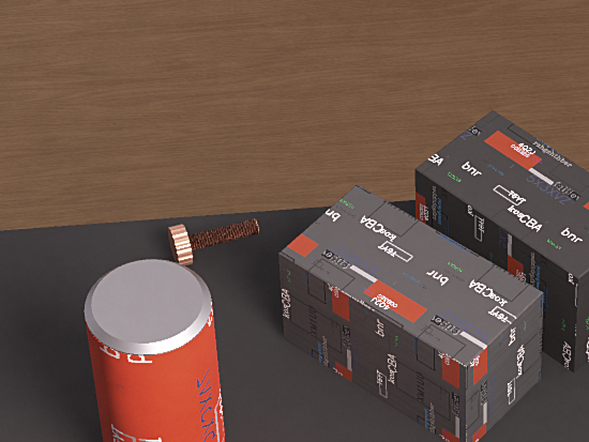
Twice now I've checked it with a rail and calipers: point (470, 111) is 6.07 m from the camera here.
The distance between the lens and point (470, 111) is 6.07 m.
